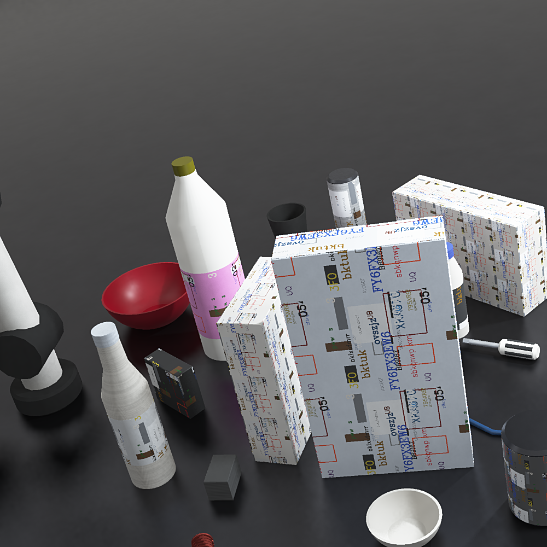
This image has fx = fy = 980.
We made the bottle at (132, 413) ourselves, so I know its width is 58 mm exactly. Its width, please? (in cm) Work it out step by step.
True size = 5.8 cm (your figure)
Answer: 5.8 cm
